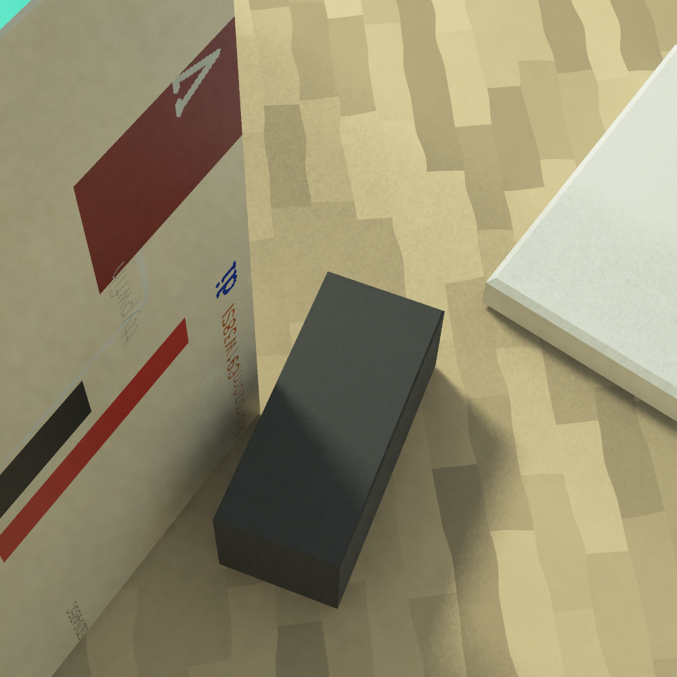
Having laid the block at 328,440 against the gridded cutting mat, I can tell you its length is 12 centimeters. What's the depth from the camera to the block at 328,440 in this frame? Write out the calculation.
Actual size = 12.0 cm (from the question)
Edges: (268, 582), (385, 291)
Size in pixels = √((385 - 268)² + (582 - 291)²) = 314 px
Focal length ≈ 1420 px
Distance from the camera = focal length · actual size / size in pixels = 1420 · 12.0 / 314 = 54.3 cm
